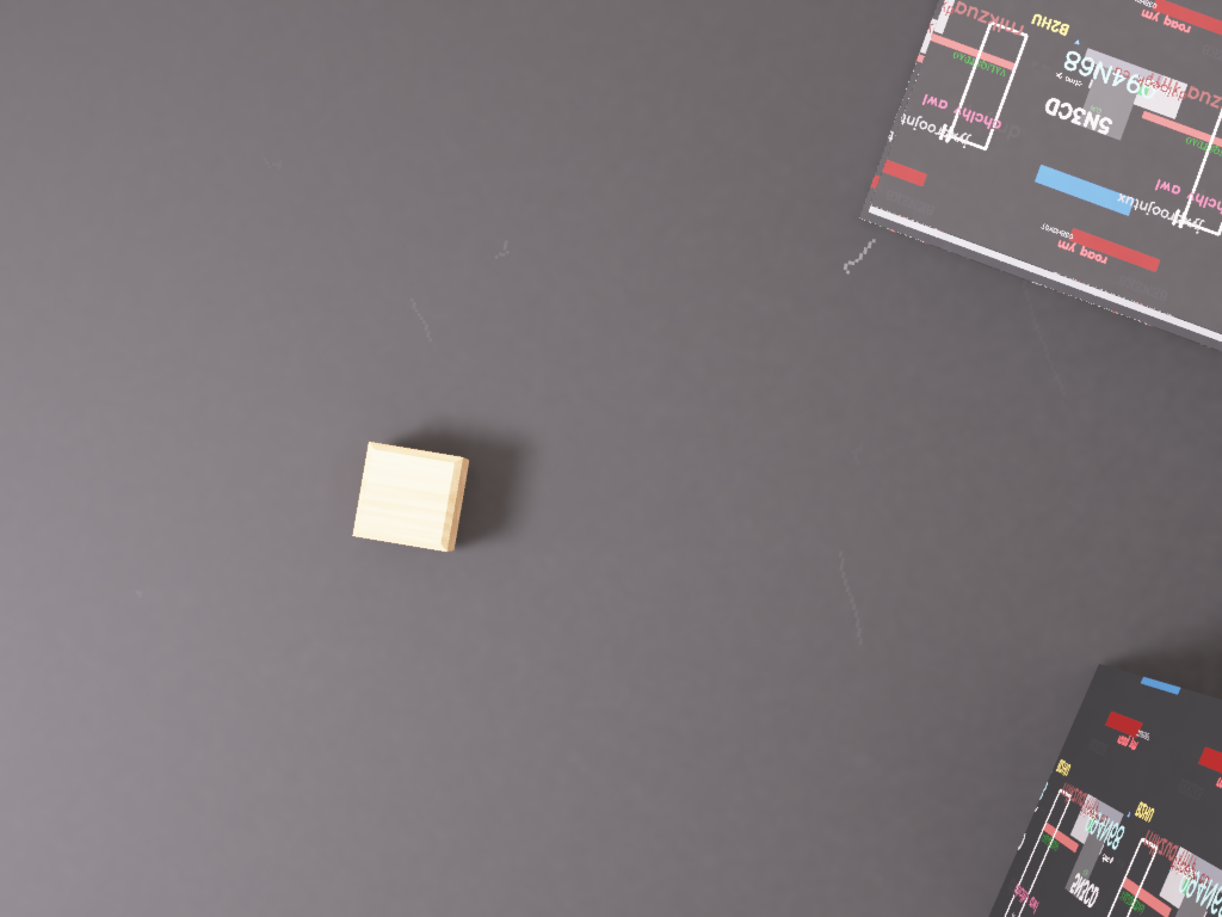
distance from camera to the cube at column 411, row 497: 38.3 centimetres.
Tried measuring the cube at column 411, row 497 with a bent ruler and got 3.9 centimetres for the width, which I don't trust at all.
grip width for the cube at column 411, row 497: 2.1 centimetres.
